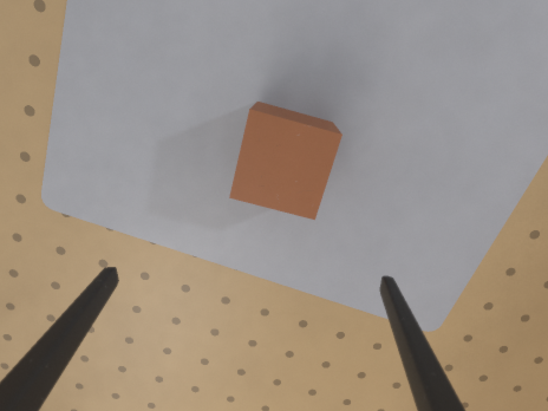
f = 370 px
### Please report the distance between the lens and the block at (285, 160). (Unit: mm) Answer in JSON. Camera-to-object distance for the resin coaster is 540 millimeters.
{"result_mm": 208}

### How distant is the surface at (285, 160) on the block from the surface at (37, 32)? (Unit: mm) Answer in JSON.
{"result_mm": 180}

